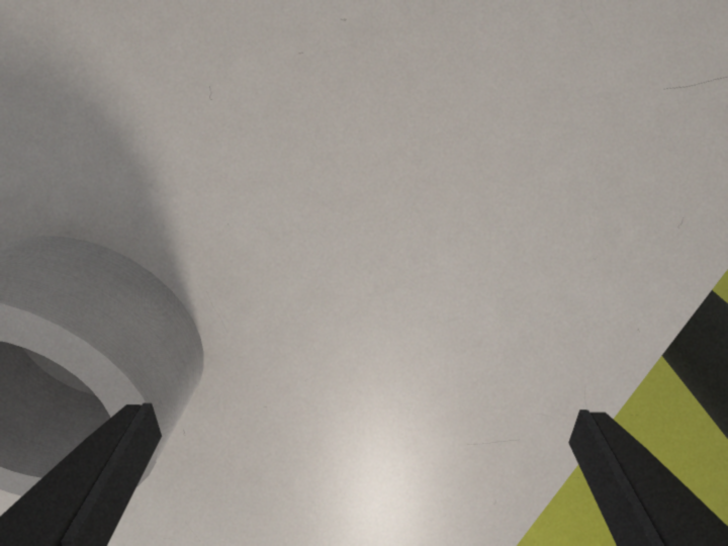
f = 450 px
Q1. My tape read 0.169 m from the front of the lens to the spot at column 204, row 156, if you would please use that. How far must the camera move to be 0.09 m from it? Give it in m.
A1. 0.079 m.

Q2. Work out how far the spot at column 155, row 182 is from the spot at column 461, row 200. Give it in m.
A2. 0.119 m.

